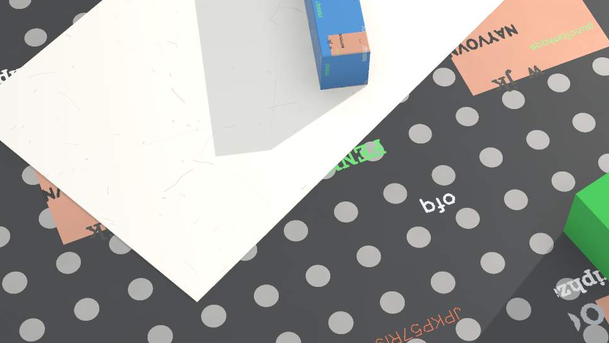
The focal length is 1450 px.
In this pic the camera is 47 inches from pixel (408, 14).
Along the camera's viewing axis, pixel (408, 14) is 47 inches out.
